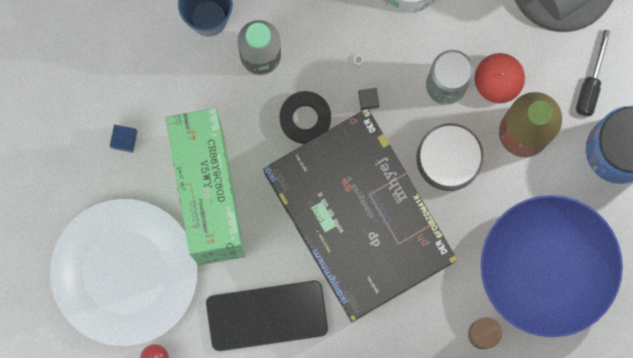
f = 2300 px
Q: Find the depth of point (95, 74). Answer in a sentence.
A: The distance from the camera to point (95, 74) is 2.98 metres.
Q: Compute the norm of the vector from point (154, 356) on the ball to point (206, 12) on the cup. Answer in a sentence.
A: The vector from point (154, 356) on the ball to point (206, 12) on the cup has a length of 0.45 metres.
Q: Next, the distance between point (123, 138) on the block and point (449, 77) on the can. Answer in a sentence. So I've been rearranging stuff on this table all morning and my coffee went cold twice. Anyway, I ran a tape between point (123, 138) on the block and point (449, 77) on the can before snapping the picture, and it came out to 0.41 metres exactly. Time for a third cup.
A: Between point (123, 138) on the block and point (449, 77) on the can, the distance is 0.41 metres.
